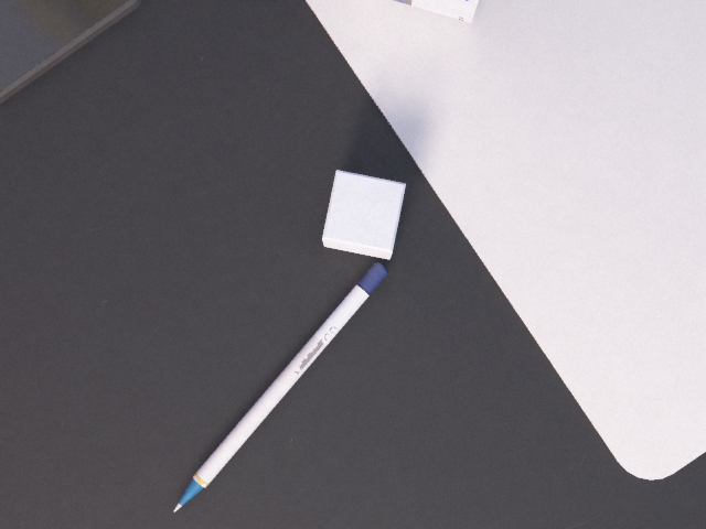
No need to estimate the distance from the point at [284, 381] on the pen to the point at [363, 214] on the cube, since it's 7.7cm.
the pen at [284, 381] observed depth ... 39.6cm
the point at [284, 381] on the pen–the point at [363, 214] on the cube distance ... 7.7cm
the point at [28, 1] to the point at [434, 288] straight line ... 21.2cm
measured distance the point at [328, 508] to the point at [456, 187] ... 14.4cm
